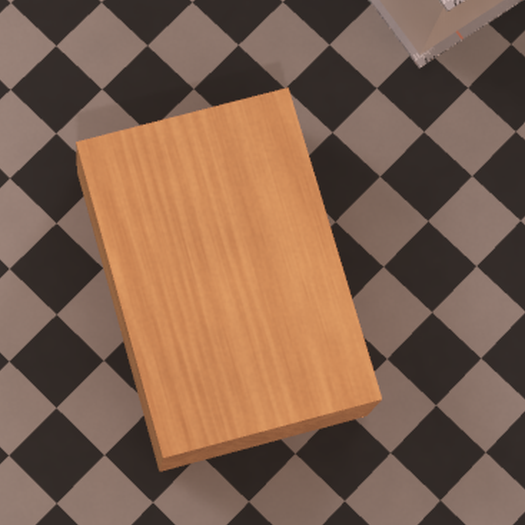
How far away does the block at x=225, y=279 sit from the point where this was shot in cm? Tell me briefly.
Depth: 36.5 centimetres.
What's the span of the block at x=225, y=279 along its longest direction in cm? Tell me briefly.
Around 6.3 centimetres long.
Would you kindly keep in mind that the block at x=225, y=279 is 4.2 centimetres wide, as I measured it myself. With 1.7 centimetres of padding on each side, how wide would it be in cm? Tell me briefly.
Going by the figure you gave, it's 7.6 centimetres.
